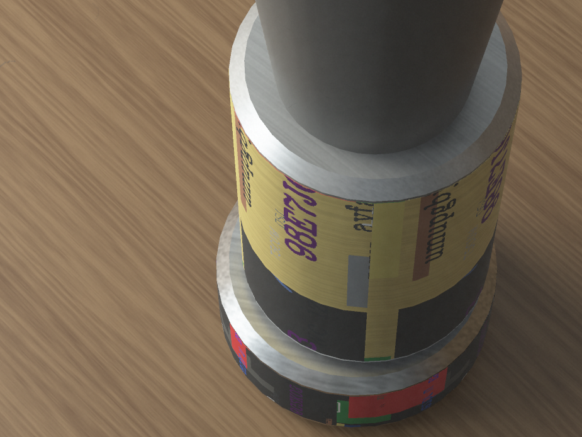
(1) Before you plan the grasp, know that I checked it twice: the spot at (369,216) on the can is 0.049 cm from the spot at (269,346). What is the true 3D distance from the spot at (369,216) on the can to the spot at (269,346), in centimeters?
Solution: I think there's been a mix-up: it looks like 10.2 cm, not 0.049 cm.
